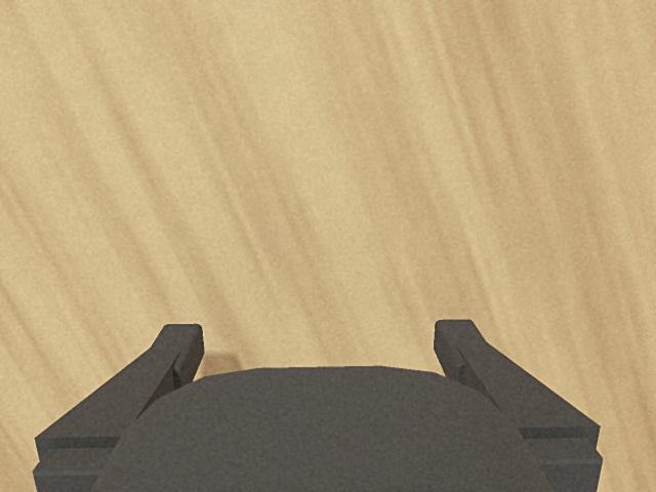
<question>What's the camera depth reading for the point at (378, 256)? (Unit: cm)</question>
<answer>Approx. 13.9 centimeters</answer>
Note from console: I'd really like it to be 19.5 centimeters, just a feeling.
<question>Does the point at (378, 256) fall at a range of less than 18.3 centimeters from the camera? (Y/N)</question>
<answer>Y</answer>
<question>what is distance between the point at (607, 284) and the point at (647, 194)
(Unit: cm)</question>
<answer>Approx. 2.7 centimeters</answer>
